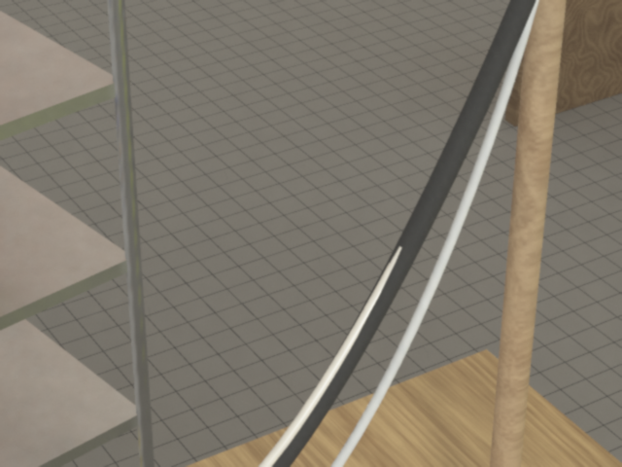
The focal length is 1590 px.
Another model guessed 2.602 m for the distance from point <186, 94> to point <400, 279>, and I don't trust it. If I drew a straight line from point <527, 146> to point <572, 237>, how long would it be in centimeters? roughly 212.4 centimeters
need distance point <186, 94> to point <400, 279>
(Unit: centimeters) They're about 262.8 centimeters apart.
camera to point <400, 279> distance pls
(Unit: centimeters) Around 75.3 centimeters.
